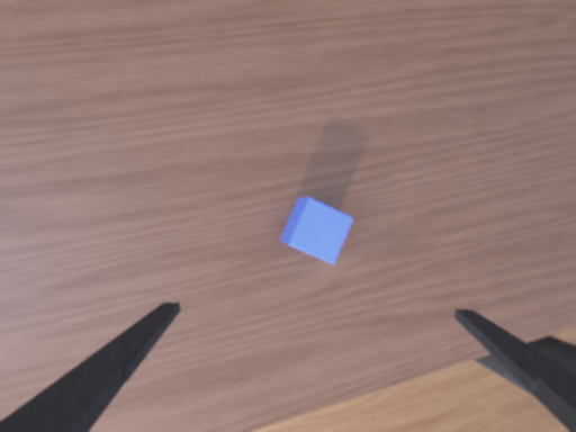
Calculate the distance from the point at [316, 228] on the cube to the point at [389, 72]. 167 millimeters
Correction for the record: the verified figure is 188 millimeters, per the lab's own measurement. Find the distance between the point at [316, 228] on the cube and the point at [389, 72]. 188 millimeters
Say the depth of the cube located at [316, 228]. 270 millimeters
